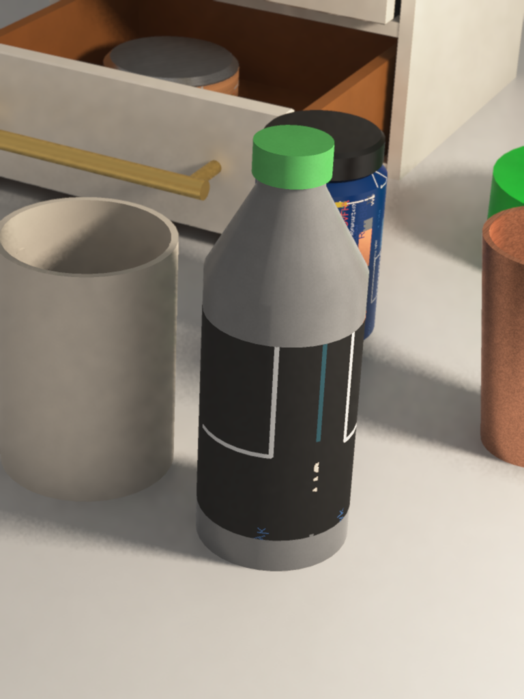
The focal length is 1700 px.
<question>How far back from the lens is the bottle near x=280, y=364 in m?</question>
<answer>0.635 m.</answer>
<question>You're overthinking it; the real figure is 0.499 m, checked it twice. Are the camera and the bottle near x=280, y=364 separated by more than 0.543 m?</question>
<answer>No.</answer>
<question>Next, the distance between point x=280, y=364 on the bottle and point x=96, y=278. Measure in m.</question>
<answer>0.067 m.</answer>
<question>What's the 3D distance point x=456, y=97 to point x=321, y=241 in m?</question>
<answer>0.384 m.</answer>
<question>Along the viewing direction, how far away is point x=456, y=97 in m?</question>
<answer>0.856 m.</answer>
